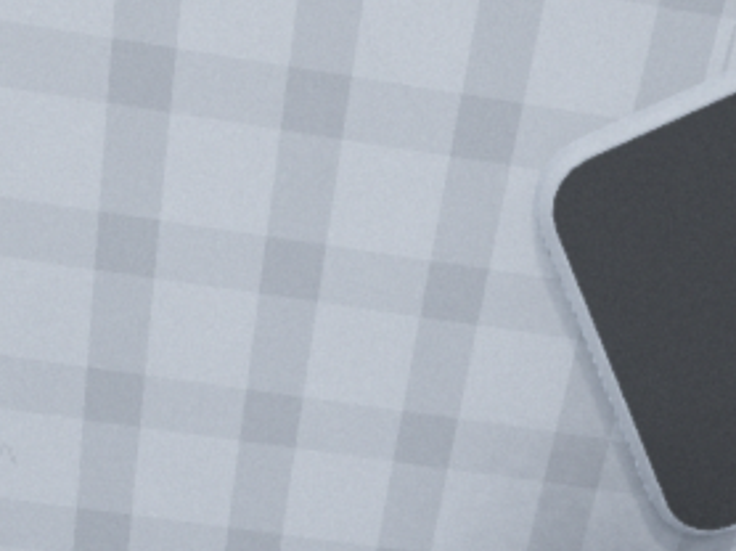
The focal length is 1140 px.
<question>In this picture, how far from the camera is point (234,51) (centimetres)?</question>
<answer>18.5 centimeters</answer>
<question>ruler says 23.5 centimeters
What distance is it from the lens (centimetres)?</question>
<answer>23.5 centimeters</answer>
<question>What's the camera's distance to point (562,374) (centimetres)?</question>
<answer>25.7 centimeters</answer>
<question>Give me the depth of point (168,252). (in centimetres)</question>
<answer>24.6 centimeters</answer>
